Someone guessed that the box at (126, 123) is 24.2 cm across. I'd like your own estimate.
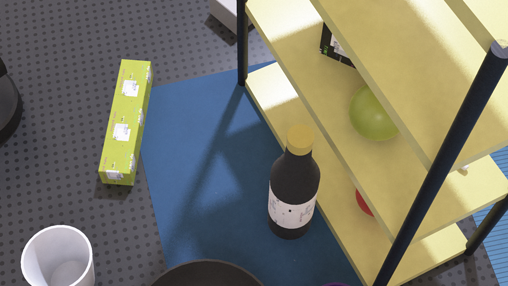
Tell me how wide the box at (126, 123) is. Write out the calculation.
Distance ~ 102.7 cm
Opposite edges: (109, 119), (144, 125)
Size in pixels = sqrt((144 - 109)**2 + (125 - 119)**2) = 36 px
Focal length ~ 730 px
Actual size = distance * size in pixels / focal length = 102.7 * 36 / 730 = 5.1 cm
